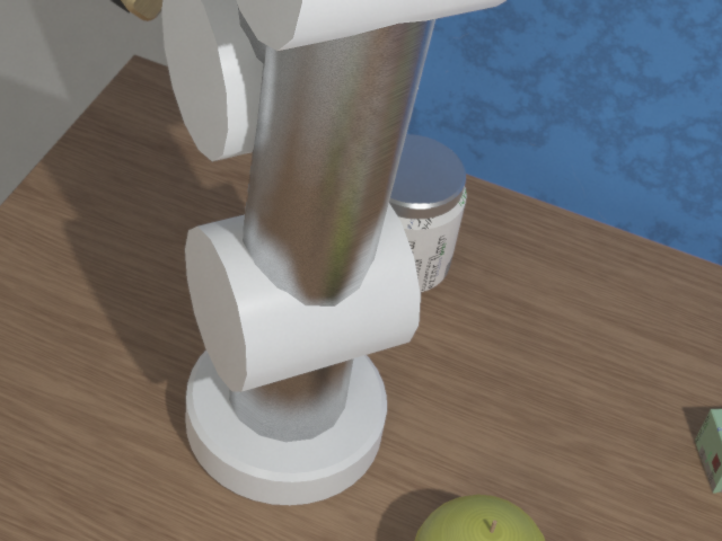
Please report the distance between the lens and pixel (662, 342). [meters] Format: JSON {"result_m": 0.999}
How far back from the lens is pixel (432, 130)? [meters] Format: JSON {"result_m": 1.256}
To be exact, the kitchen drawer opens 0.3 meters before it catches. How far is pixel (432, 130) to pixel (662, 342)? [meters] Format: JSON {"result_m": 0.353}
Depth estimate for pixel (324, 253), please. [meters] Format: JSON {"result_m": 0.719}
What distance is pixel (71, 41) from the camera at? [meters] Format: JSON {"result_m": 2.124}
